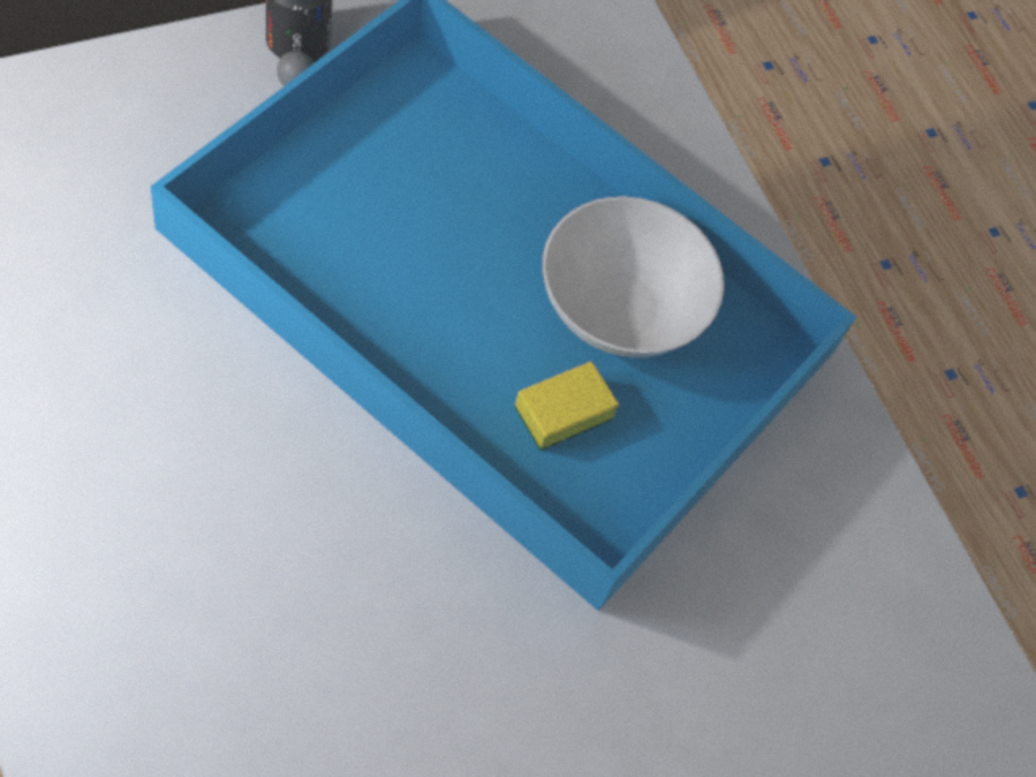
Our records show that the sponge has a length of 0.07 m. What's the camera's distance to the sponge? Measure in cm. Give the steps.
Actual span ≈ 7.0 cm, as given
Opposite edges: (523, 423), (607, 388)
Span in the image = √((607 − 523)² + (423 − 388)²) = 91 px
Focal length ≈ 1540 px
Distance = focal length × actual span ÷ span in the image = 1540 × 7.0 ÷ 91 = 118.5 cm
